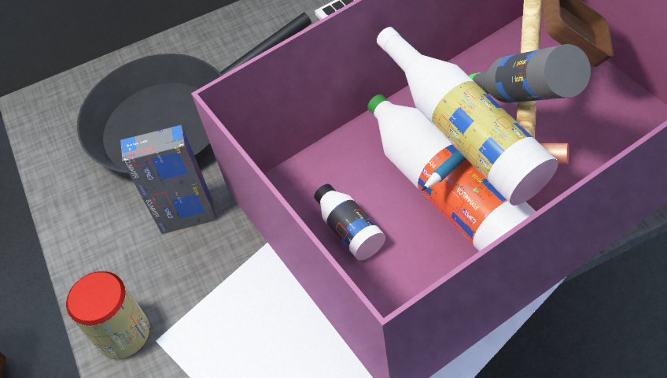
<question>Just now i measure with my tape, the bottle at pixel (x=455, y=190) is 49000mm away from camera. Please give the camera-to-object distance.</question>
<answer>Roughly 1043mm. The 49000mm figure must have the wrong number or unit.</answer>
